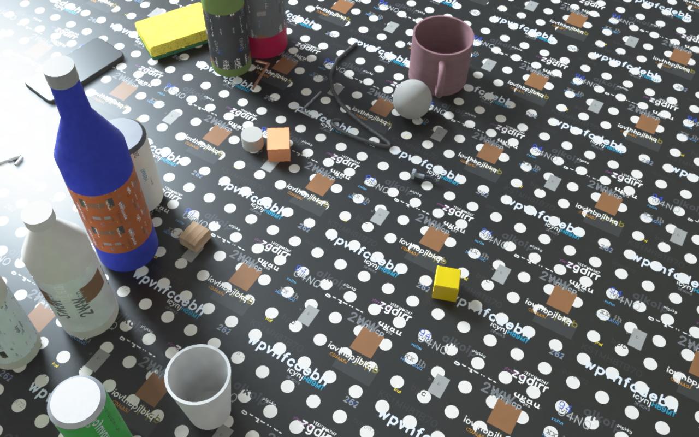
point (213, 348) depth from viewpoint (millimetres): 764
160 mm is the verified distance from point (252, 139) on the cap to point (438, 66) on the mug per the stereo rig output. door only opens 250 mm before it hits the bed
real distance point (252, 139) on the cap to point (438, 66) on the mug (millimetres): 160
